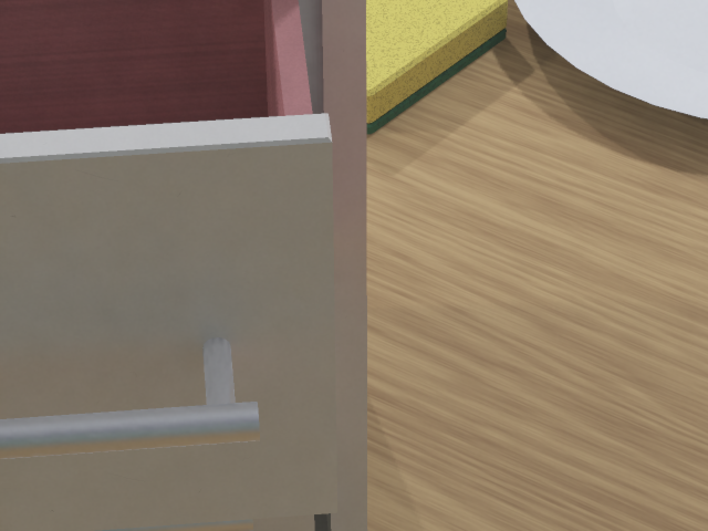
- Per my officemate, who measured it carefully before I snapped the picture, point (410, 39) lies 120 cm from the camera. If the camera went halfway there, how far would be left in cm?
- 60 cm
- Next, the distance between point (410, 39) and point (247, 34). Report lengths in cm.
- roughly 36.6 cm
